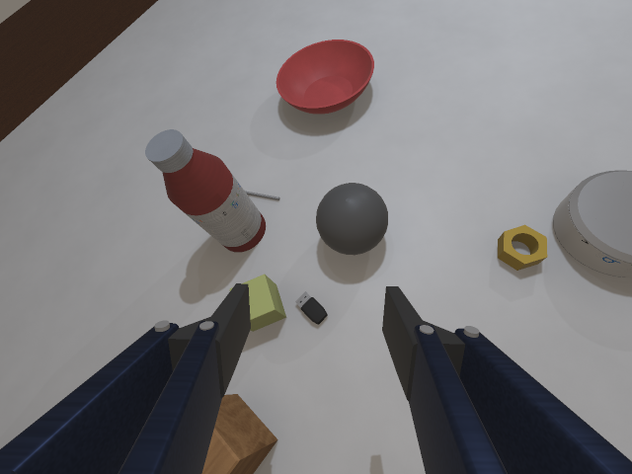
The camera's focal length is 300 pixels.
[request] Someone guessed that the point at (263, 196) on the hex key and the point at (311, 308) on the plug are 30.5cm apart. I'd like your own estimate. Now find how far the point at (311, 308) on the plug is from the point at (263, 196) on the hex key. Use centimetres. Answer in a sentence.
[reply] The point at (263, 196) on the hex key and the point at (311, 308) on the plug are 14.7cm apart.
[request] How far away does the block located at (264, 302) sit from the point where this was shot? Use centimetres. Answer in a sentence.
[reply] The block located at (264, 302) is at a depth of 26.1cm.
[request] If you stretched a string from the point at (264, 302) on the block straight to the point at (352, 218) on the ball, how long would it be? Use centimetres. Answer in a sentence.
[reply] From the point at (264, 302) on the block to the point at (352, 218) on the ball it is 10.4cm.
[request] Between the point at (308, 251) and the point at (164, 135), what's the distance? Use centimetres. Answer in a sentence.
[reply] The 3D distance between the point at (308, 251) and the point at (164, 135) comes to 16.4cm.
